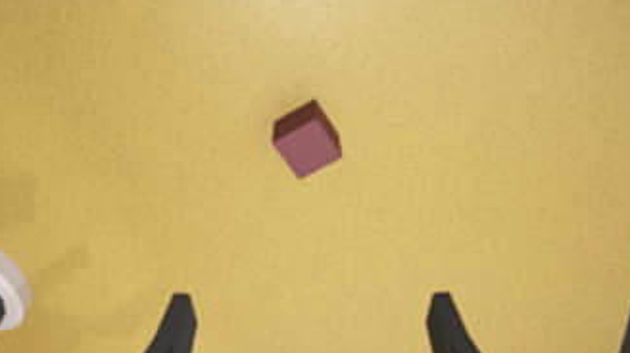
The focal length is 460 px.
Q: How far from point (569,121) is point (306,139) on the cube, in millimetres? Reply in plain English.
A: The 3D distance between point (306,139) on the cube and point (569,121) comes to 157 millimeters.
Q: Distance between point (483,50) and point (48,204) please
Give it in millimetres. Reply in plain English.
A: In the real scene, point (483,50) and point (48,204) are separated by 274 millimeters, point to point.
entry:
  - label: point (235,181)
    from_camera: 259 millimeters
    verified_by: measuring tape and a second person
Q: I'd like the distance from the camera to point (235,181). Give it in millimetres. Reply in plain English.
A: The scene depth at point (235,181) is 259 millimeters.
